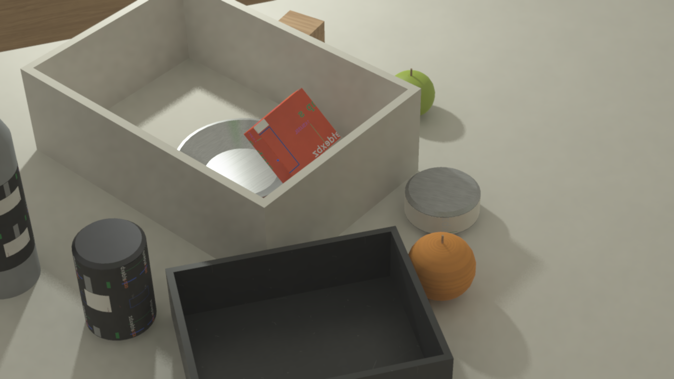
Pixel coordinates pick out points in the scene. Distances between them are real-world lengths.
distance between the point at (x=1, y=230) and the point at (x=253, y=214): 0.26 m.
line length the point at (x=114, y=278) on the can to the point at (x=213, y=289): 0.12 m.
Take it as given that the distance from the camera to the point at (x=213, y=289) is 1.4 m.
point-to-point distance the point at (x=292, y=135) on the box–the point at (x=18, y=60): 0.46 m.
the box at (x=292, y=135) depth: 1.53 m.
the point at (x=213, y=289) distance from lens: 1.4 m.
